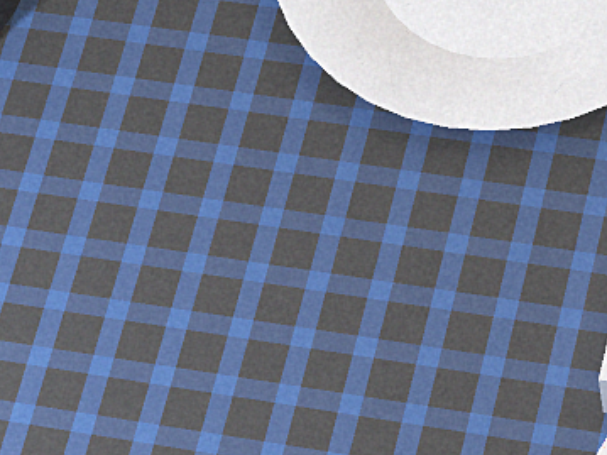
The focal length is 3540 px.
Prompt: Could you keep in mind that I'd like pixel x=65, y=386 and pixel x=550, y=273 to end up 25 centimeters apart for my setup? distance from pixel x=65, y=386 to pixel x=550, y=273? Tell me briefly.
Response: Roughly 22 centimeters.

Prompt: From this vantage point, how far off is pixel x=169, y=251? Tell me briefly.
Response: 161 centimeters from the camera.

